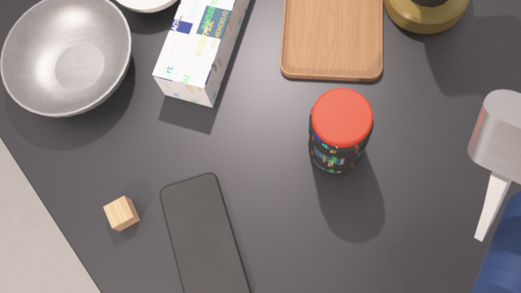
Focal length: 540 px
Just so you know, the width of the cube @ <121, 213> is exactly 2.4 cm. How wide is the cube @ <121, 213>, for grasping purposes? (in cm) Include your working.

Actual size = 2.4 cm, as given
No estimate is needed, so the answer is 2.4 cm.
